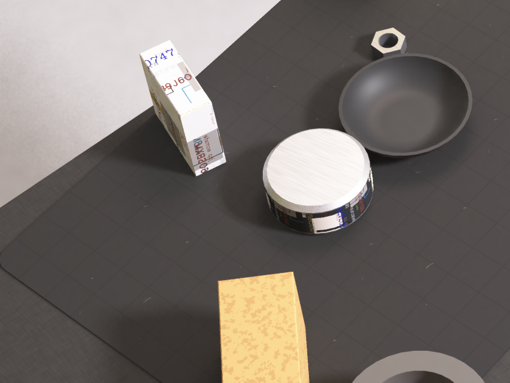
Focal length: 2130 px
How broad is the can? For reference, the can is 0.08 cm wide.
That 0.08 cm doesn't fit this picture. I'd estimate 0.08 m.

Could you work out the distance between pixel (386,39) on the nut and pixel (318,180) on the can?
0.18 m.

